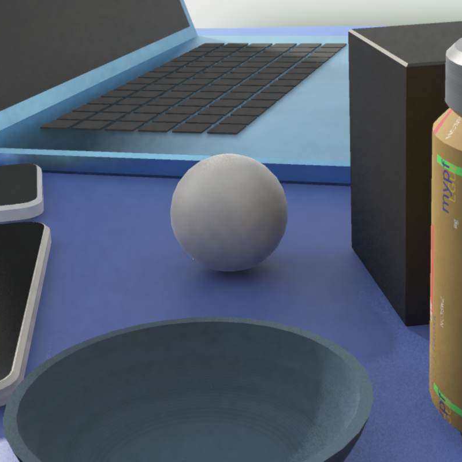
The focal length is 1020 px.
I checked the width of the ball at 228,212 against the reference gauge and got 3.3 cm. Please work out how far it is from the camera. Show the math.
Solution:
True span = 3.3 cm, as given
Edges: (170, 212), (287, 212)
Span in the image = 287 - 170 = 117 px
Distance = focal length * true span / span in the image = 1020 * 3.3 / 117 = 28.8 cm
